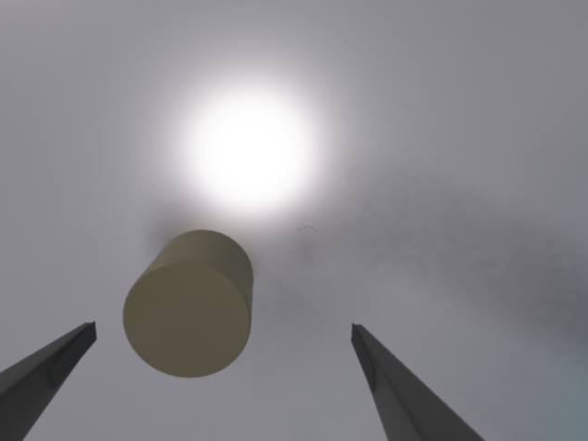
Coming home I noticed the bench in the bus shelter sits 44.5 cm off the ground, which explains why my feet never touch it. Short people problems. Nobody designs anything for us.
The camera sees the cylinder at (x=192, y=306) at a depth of 12.9 cm.
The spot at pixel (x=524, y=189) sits 17.4 cm from the camera.
